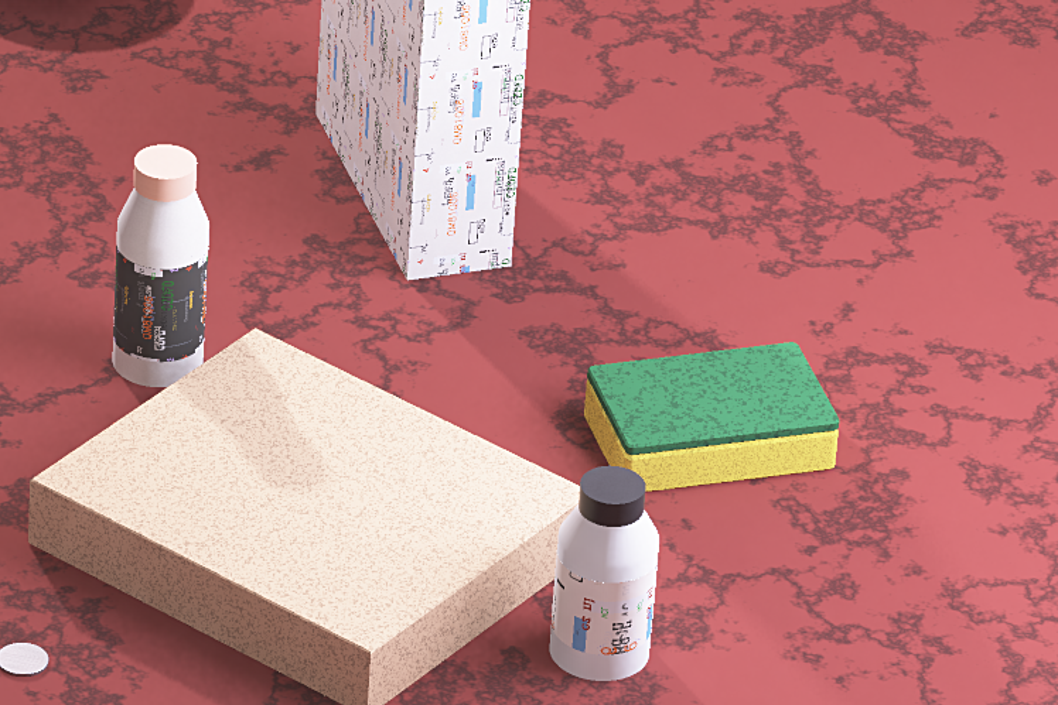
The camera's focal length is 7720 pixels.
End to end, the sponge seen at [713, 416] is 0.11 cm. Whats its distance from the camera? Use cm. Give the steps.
0.11 cm can't be right, so I'll go by the picture.
Real size ≈ 11.4 cm
Edge pixels: (593, 431), (829, 403)
Apparent size = sqrt((829 - 593)^2 + (431 - 403)^2) = 238 px
Distance = focal length * real size / apparent size = 7720 * 11.4 / 238 = 369.8 cm
